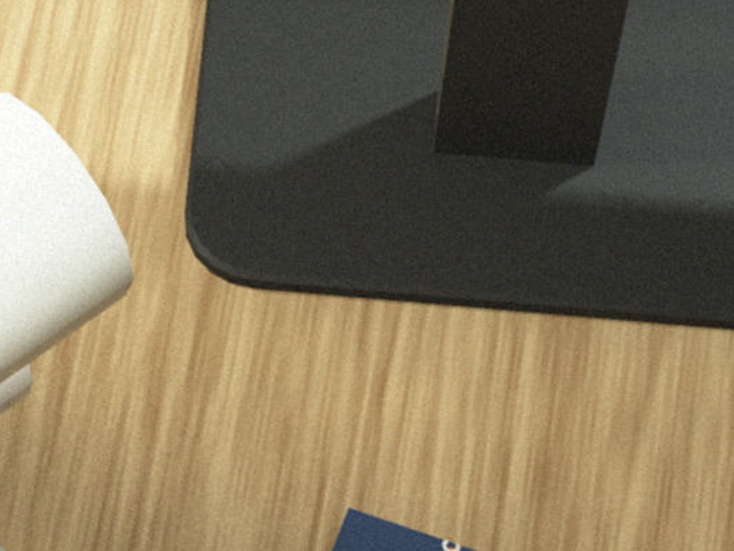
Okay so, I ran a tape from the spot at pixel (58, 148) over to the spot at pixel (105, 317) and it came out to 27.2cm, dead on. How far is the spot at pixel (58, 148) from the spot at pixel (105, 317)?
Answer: 27.2cm.
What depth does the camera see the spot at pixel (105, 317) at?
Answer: 93cm.
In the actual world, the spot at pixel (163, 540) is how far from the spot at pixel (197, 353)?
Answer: 5.1cm.
